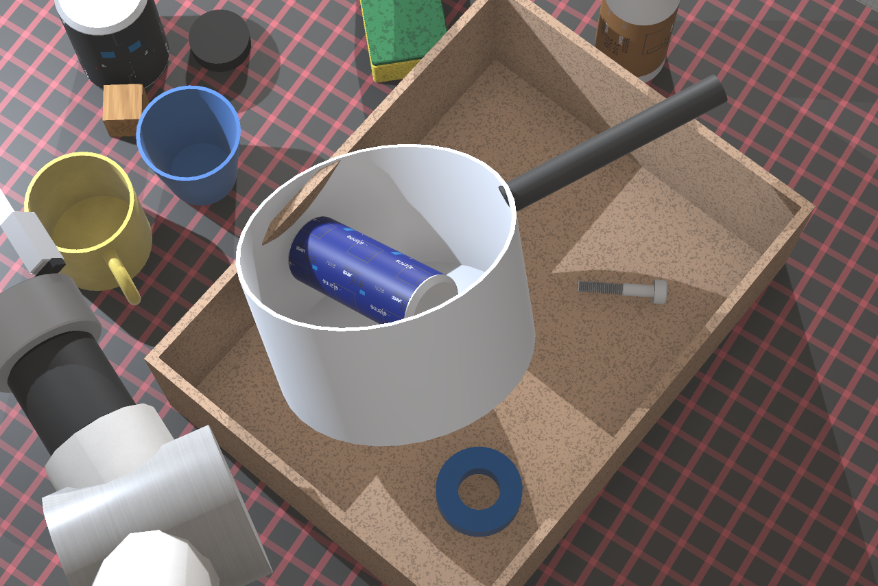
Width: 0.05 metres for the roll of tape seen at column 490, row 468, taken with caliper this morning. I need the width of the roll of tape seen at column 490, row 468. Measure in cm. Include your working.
True size ≈ 5.0 cm (as stated)
So the width is 5.0 cm.
